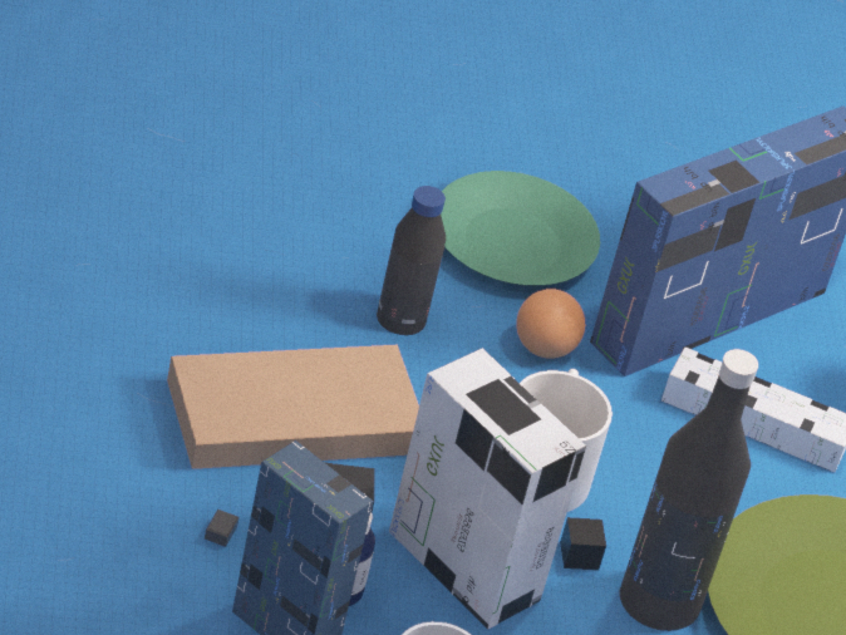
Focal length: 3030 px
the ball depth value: 2.9 m
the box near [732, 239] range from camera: 2.91 m
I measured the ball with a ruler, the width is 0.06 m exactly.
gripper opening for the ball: 0.06 m
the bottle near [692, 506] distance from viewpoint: 2.46 m
